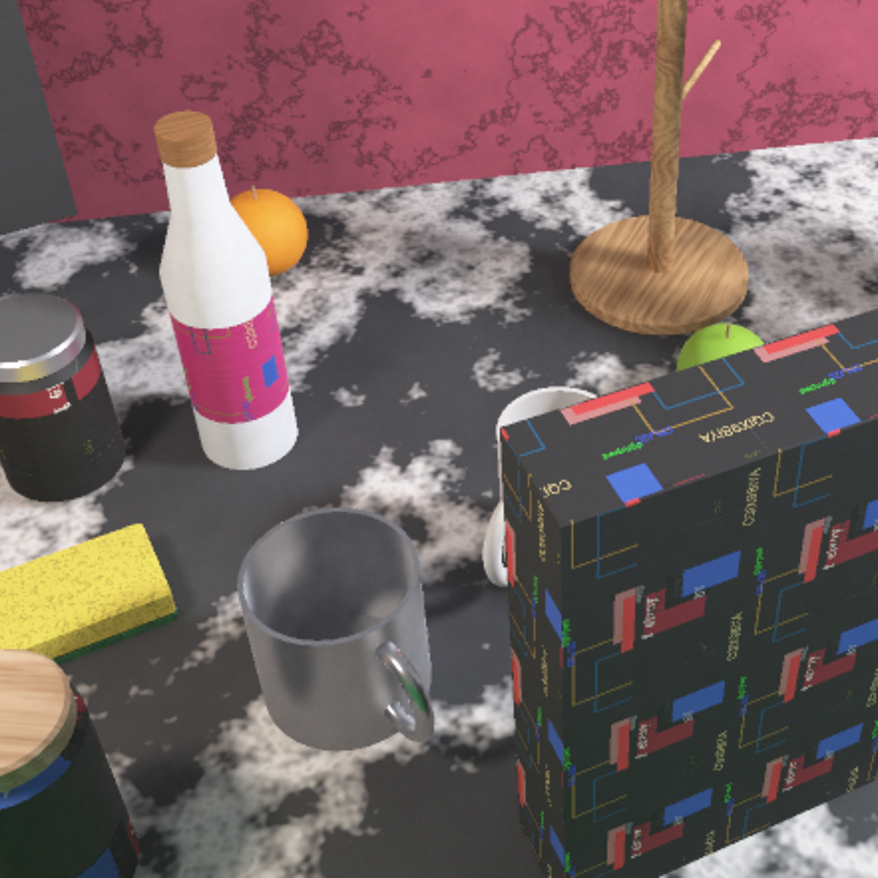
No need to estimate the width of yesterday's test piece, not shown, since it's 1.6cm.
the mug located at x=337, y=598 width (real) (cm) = 9
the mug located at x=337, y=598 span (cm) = 13
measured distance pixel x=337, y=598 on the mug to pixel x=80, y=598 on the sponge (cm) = 14
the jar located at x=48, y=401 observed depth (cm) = 81
